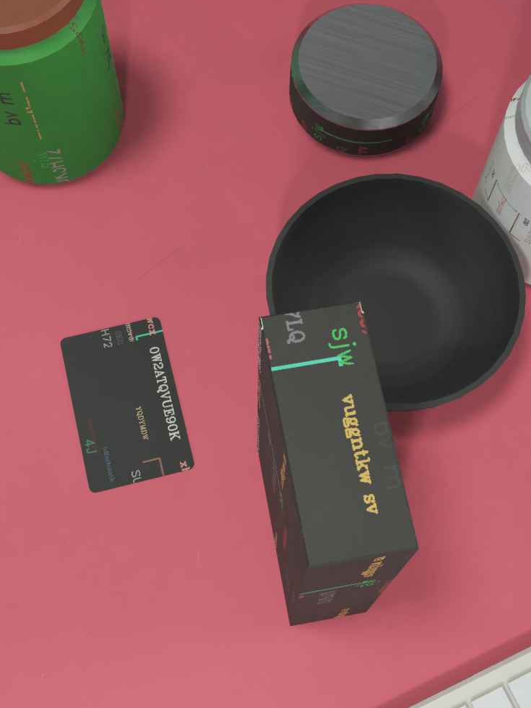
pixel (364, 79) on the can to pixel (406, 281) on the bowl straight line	11 cm.
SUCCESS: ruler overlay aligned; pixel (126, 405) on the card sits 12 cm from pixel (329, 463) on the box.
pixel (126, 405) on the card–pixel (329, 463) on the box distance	12 cm.
